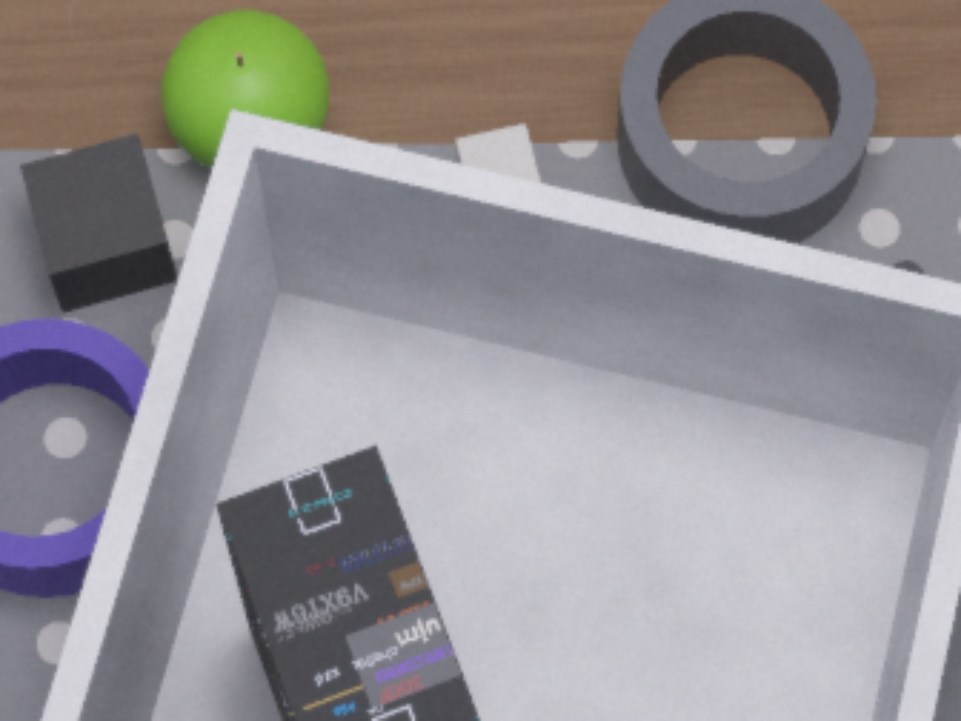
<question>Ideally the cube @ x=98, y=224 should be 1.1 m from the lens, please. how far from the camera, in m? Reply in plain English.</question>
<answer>Around 1.42 m.</answer>
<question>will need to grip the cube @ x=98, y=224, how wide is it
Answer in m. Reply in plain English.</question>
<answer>I'd say 0.05 m.</answer>
